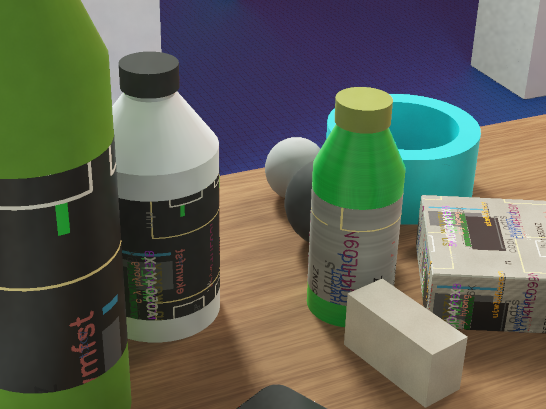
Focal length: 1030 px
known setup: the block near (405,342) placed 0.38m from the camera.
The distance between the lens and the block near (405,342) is 0.38m.
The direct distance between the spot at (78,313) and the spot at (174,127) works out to 0.08m.
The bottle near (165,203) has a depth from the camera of 0.38m.
